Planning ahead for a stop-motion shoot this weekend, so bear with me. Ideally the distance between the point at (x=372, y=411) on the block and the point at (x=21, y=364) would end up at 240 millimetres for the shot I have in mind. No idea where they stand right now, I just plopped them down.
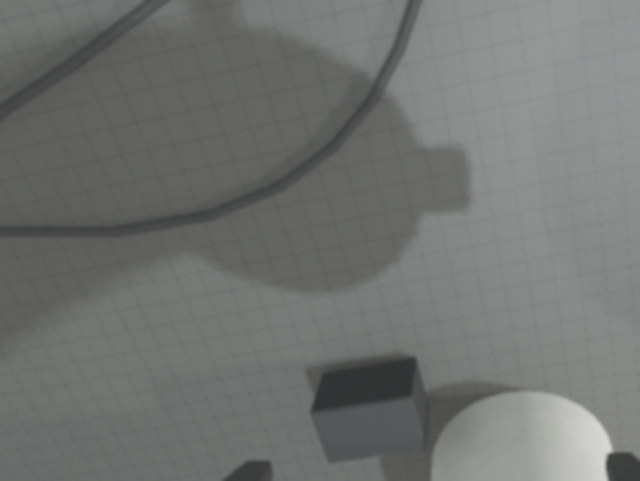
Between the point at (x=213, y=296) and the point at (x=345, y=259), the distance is 59 millimetres.
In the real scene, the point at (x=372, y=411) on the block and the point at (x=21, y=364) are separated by 162 millimetres, point to point.
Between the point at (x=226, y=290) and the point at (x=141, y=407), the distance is 77 millimetres.
